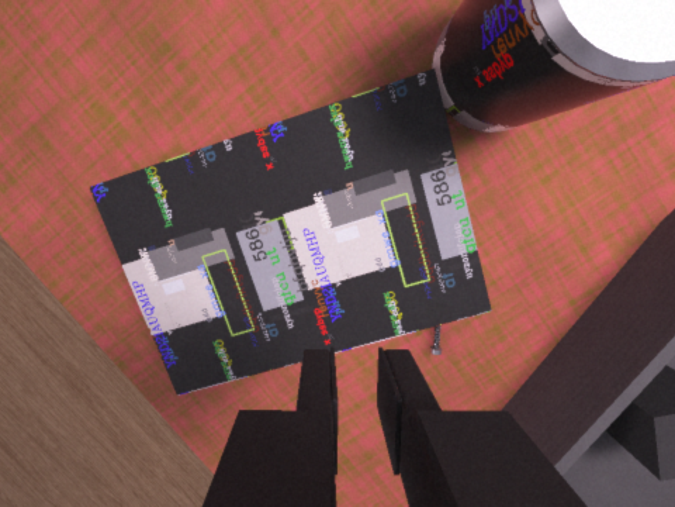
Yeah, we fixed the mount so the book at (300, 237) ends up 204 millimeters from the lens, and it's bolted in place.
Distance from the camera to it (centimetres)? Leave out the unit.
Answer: 20.4
